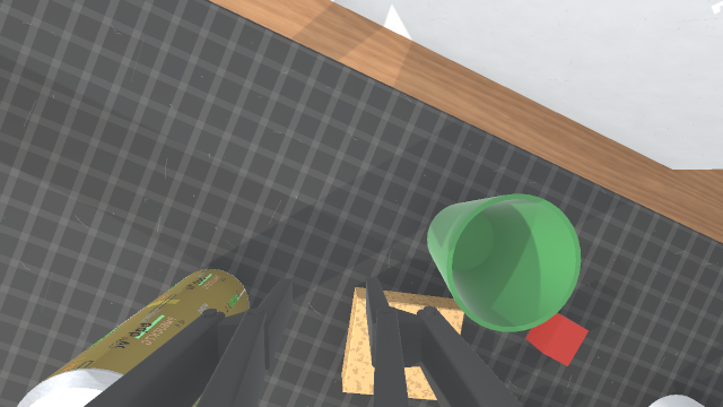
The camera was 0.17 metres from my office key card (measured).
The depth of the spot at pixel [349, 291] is 0.26 metres.
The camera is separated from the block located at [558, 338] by 0.25 metres.
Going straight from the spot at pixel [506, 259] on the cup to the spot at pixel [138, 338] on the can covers 0.22 metres.
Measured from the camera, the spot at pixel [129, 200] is 0.24 metres away.
